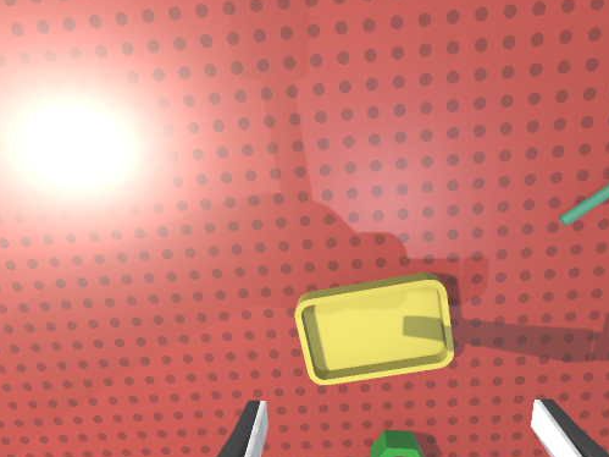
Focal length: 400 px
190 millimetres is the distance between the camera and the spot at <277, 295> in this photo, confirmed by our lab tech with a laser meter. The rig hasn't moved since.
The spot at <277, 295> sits 190 millimetres from the camera.
